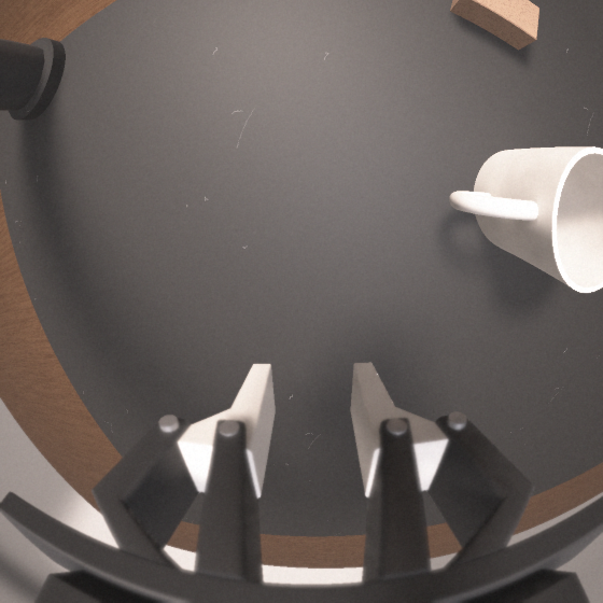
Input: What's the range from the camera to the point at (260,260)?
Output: 206 mm
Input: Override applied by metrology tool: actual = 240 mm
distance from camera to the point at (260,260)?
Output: 240 mm
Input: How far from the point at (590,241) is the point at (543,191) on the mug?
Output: 89 mm
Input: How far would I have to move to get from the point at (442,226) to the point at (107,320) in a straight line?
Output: 360 mm
